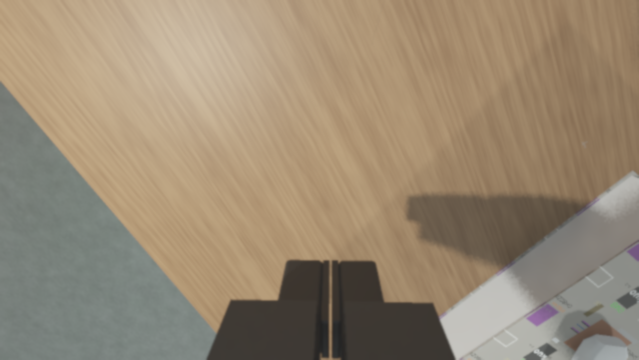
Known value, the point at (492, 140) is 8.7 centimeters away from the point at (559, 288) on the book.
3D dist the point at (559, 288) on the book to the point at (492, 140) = 8.7 centimeters.
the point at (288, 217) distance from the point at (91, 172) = 12.6 centimeters.
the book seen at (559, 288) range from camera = 16.8 centimeters.
